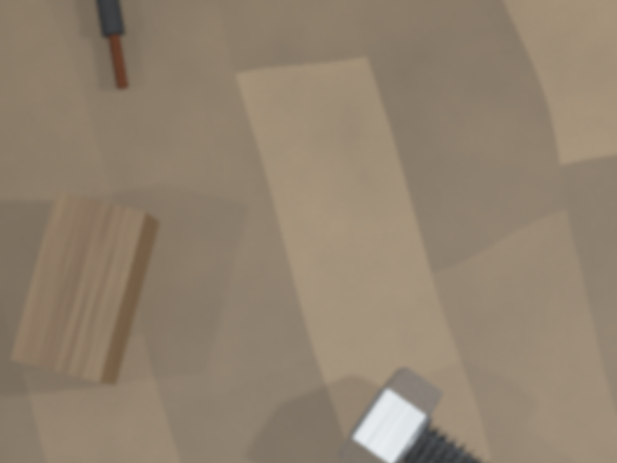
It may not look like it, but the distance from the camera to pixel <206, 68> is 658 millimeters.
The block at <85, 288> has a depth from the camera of 627 millimeters.
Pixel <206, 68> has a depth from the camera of 658 millimeters.
